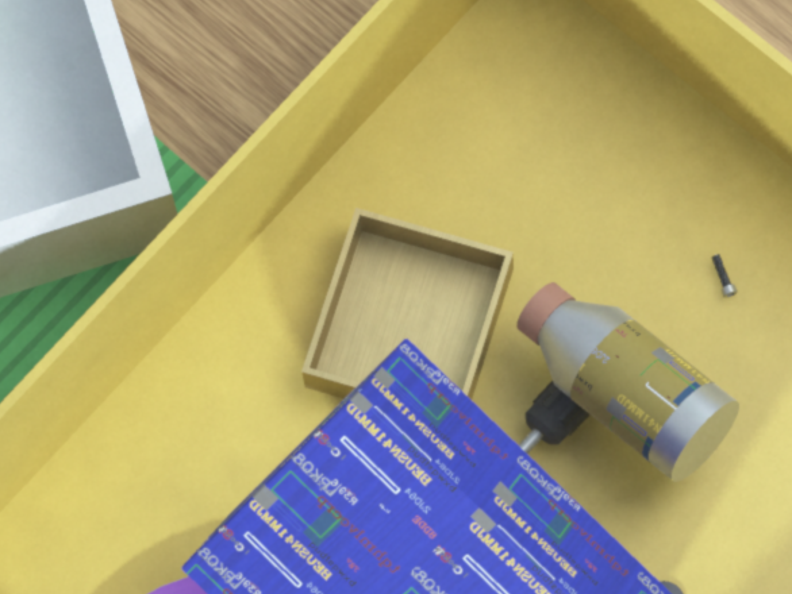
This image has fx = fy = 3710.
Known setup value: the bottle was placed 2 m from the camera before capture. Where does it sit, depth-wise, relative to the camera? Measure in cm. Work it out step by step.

Distance = 200.0 cm, as given
No estimate is needed, so the answer is 200.0 cm.
